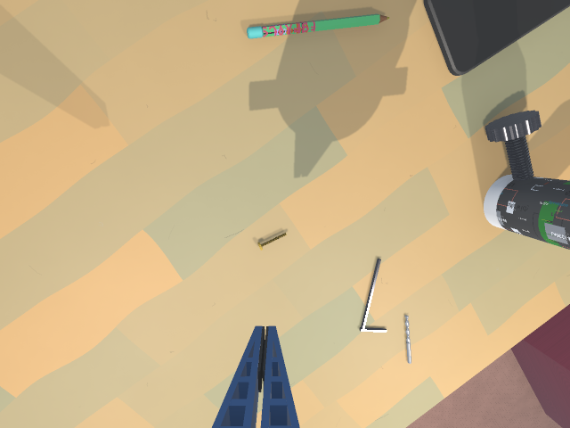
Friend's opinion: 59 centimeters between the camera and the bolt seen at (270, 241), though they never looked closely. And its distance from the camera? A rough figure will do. 26 centimeters
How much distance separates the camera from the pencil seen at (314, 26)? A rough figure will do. 23 centimeters
